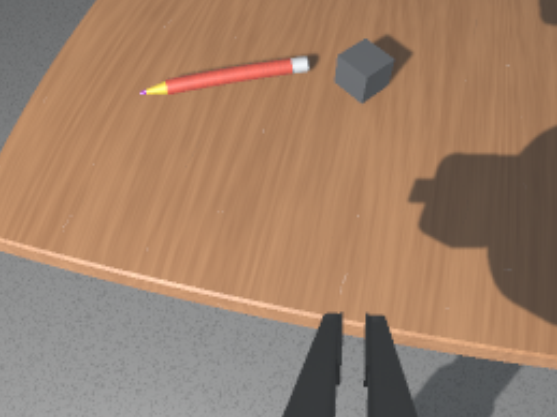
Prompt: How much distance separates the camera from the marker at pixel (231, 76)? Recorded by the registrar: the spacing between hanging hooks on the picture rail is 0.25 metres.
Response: 0.313 metres

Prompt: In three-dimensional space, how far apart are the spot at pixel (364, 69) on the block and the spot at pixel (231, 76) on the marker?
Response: 0.089 metres

